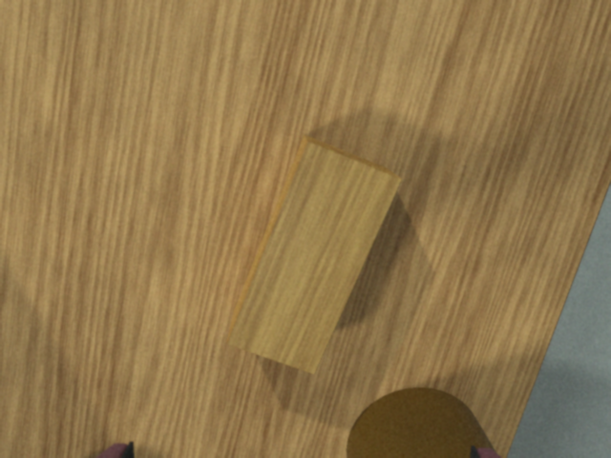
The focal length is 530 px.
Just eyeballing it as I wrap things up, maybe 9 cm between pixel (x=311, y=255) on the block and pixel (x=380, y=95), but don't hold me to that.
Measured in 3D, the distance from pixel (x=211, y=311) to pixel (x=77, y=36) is 14 cm.
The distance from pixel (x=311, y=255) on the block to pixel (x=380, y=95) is 8 cm.
